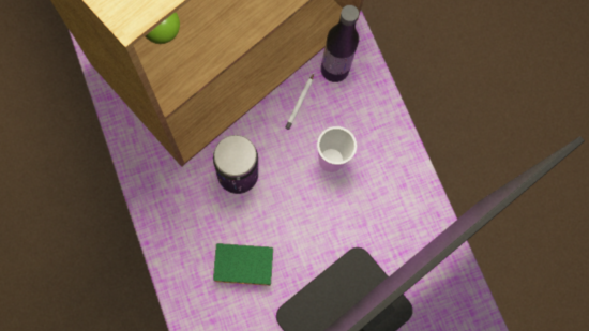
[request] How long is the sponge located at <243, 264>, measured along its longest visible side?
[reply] about 10.9 centimetres
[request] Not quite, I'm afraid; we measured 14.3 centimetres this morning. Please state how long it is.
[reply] 14.3 centimetres
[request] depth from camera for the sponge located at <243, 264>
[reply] about 156.5 centimetres
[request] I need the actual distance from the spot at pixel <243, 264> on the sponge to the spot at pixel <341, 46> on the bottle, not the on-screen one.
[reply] about 58 centimetres
